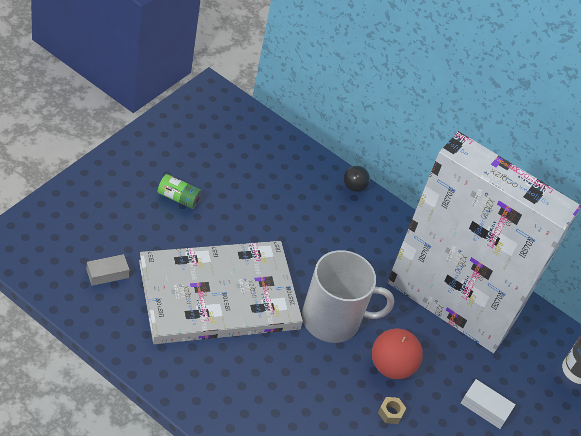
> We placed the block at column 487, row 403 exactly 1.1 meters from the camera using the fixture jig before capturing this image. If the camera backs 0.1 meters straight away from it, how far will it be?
1.2 meters
